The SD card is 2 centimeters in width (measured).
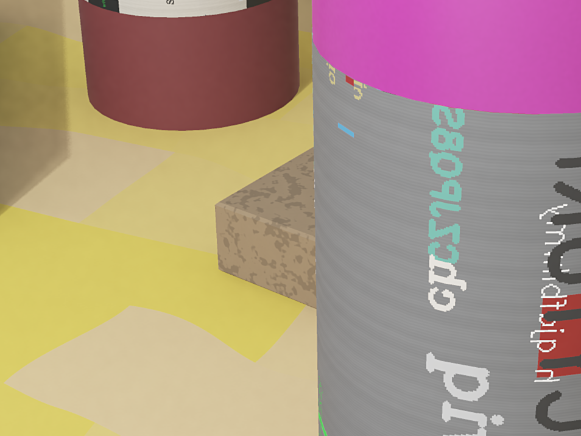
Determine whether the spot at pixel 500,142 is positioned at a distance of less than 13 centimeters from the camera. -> no
